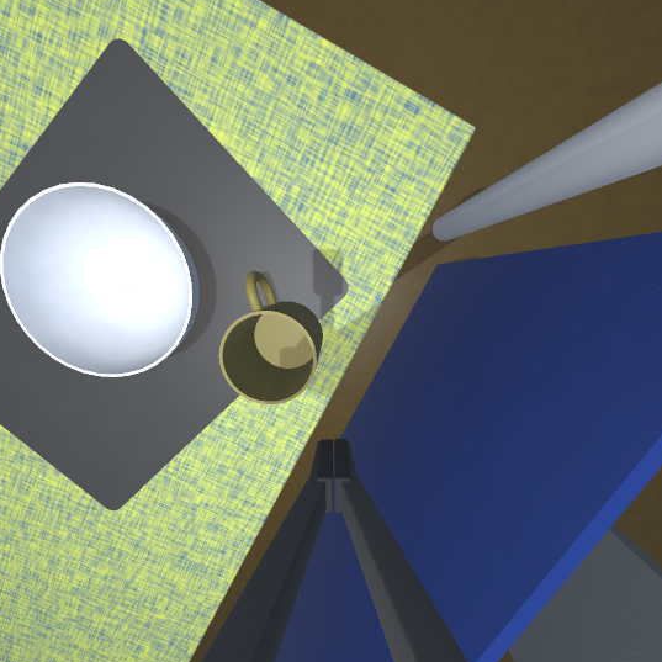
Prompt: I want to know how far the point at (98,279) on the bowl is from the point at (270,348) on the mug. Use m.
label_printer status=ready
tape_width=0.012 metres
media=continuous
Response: 0.211 metres

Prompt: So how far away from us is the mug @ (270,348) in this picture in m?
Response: 0.335 metres

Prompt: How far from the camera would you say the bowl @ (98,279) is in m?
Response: 0.322 metres

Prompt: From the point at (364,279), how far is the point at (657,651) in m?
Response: 1.663 metres

